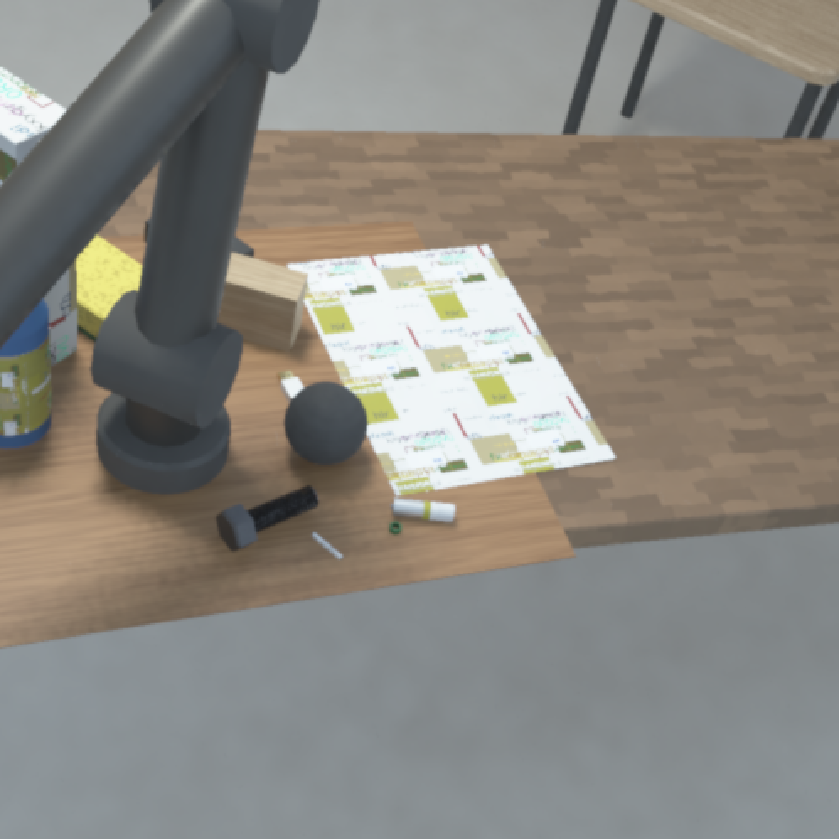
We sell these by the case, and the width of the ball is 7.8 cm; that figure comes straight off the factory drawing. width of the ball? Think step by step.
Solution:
Actual size ≈ 7.8 cm (your figure)
So the width is 7.8 cm.
